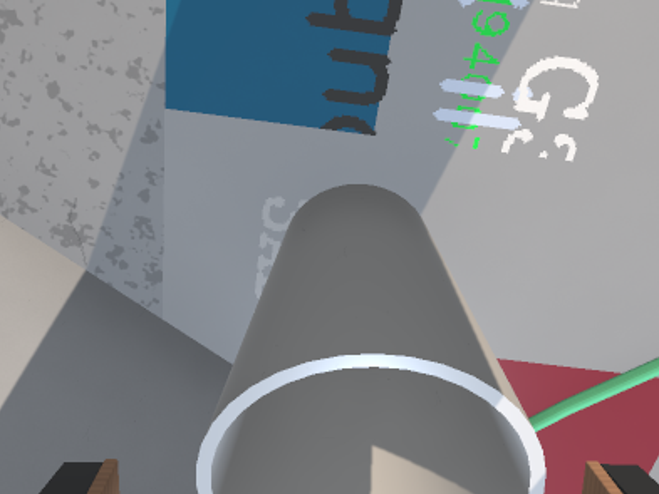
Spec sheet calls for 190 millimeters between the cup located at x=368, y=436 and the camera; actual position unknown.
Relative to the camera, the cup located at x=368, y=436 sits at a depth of 177 millimeters.
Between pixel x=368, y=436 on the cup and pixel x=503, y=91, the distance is 109 millimeters.
